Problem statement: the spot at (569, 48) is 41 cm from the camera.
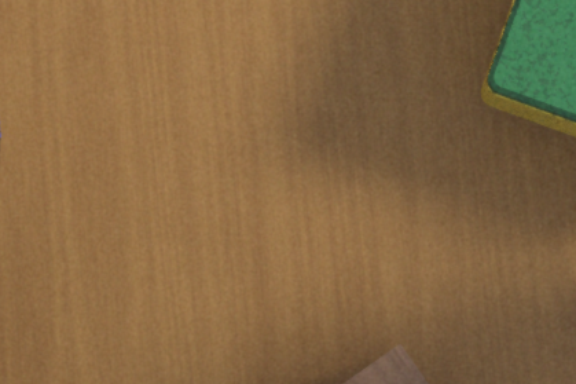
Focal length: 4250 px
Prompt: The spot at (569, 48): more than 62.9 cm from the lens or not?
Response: no

